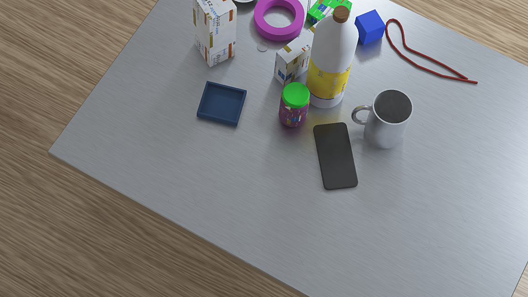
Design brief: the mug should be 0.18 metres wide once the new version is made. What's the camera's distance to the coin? About 2.07 metres.
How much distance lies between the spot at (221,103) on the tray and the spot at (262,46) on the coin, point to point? approx 0.17 metres
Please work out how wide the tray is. Somewhere near 0.09 metres.
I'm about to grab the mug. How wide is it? 0.12 metres, roughly.
